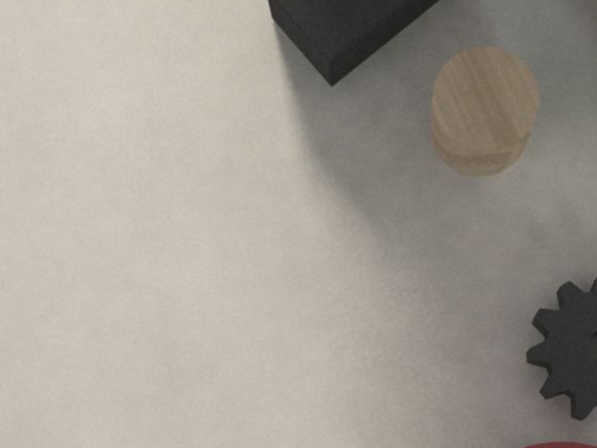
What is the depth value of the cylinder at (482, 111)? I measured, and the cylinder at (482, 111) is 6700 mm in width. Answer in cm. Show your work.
6700 mm can't be right, so I'll go by the picture.
True size ~ 3.9 cm
Edges: (431, 106), (535, 117)
Size in the image = sqrt((535 - 431)**2 + (117 - 106)**2) = 105 px
Focal length ~ 1570 px
Depth = focal length * true size / size in the image = 1570 * 3.9 / 105 = 58.3 cm
